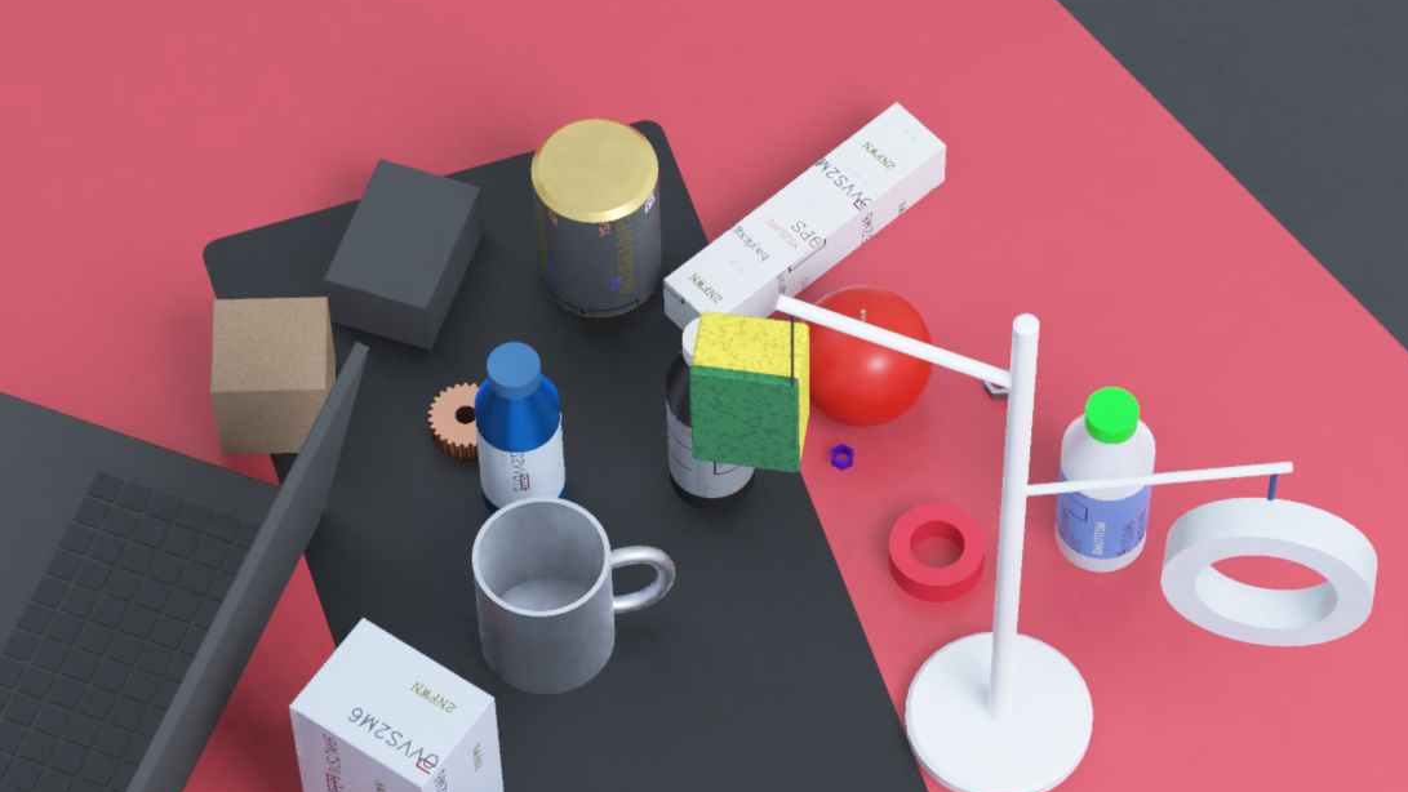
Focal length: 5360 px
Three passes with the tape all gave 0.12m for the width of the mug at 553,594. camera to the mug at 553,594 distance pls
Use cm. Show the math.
Physical size = 12.0 cm, as given
Opposite edges: (480, 529), (614, 642)
Apparent size = sqrt((614 - 480)^2 + (642 - 529)^2) = 175 px
Depth = focal length * physical size / apparent size = 5360 * 12.0 / 175 = 367.5 cm
